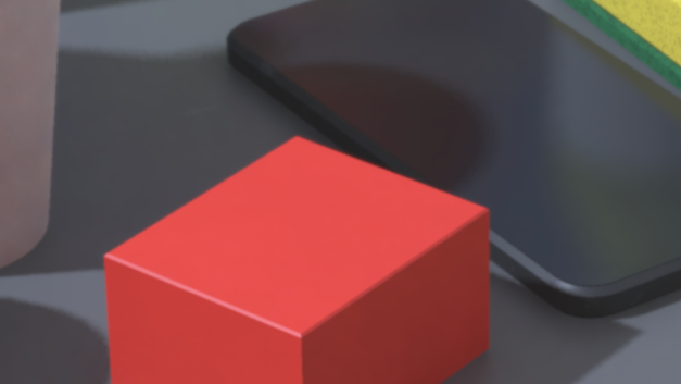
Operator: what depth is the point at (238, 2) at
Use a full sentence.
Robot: The range from the camera to the point at (238, 2) is 95.2 cm.
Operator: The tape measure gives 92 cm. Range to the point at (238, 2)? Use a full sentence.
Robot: The point at (238, 2) has a depth from the camera of 92 cm.
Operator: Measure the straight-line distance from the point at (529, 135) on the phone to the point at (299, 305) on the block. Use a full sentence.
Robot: The 3D distance between the point at (529, 135) on the phone and the point at (299, 305) on the block comes to 12.9 cm.
